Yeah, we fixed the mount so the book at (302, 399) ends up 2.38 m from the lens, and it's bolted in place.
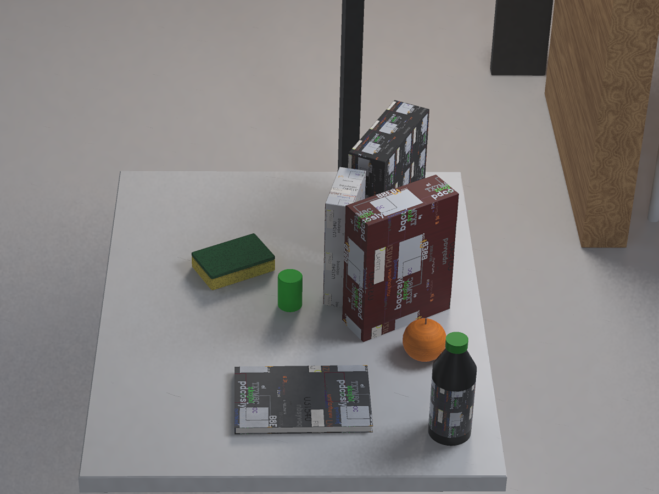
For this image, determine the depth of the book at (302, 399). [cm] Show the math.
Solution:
Distance ≈ 238.0 cm (your figure)
No estimate is needed, so the answer is 238.0 cm.
